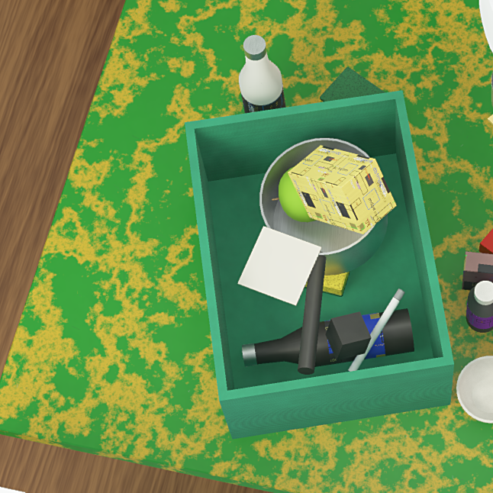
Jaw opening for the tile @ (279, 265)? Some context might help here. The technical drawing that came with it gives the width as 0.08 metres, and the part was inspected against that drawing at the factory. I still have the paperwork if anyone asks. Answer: 0.08 metres.
